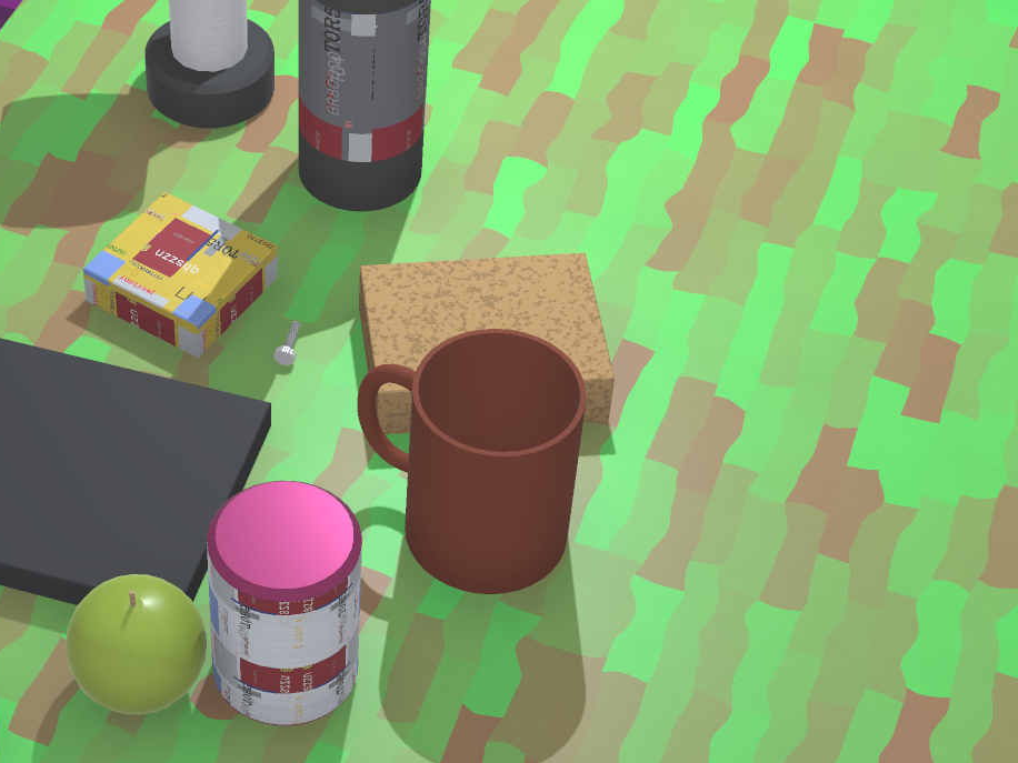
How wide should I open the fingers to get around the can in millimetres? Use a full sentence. The physical width of the can comes out to 72 millimeters.
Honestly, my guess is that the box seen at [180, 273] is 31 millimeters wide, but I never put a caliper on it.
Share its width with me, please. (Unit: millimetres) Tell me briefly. The box seen at [180, 273] has a width of 88 millimeters.
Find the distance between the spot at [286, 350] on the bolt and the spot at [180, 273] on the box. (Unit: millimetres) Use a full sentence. The direct distance between the spot at [286, 350] on the bolt and the spot at [180, 273] on the box works out to 78 millimeters.
